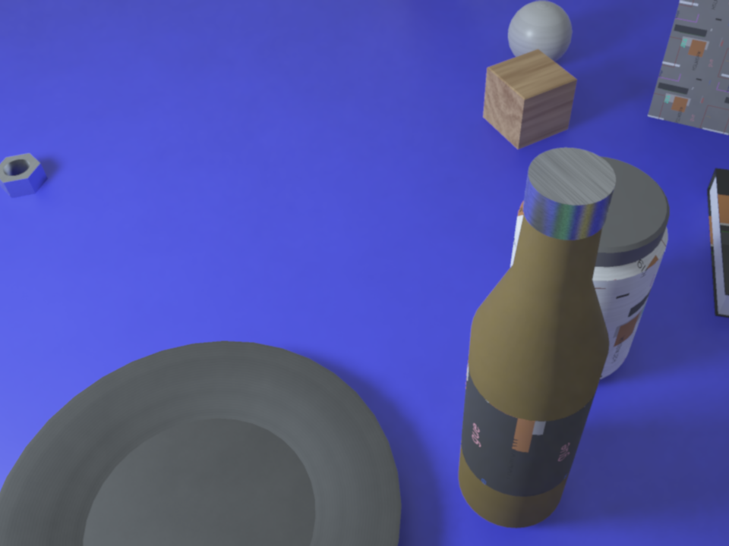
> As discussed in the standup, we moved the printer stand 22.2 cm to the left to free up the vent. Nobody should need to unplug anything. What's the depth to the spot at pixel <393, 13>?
77.7 cm
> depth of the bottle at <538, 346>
30.5 cm
